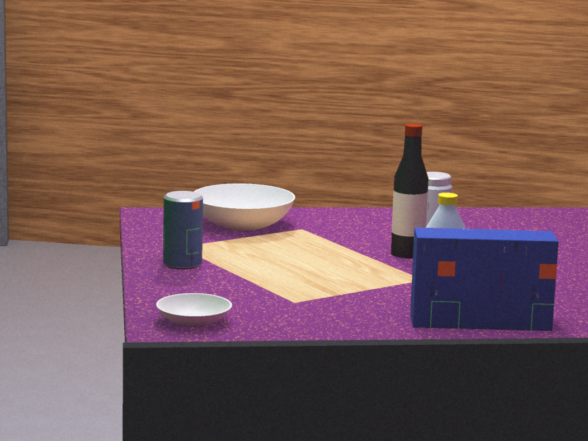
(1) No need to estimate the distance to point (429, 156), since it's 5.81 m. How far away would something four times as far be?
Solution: 23.24 m
